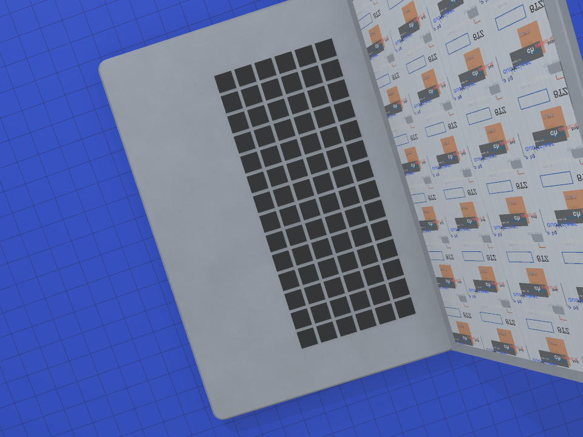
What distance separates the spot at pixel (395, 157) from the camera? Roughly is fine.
0.56 m.
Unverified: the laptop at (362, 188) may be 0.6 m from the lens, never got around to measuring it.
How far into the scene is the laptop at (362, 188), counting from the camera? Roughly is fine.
0.56 m.
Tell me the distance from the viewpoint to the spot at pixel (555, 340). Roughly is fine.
0.45 m.
